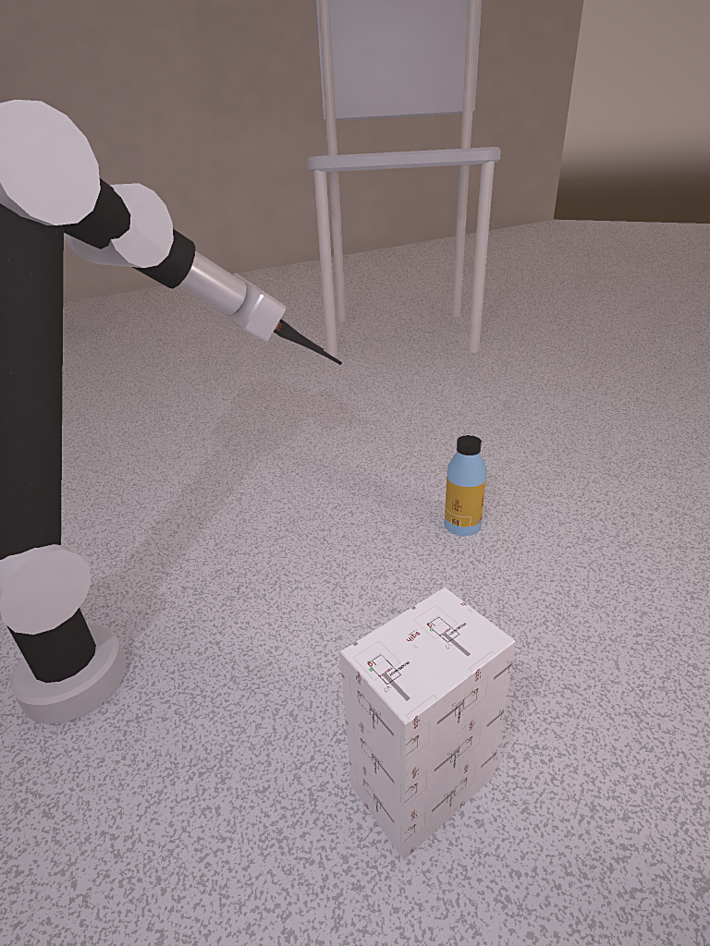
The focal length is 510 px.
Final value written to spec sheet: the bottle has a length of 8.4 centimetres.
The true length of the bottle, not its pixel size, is 8.4 centimetres.
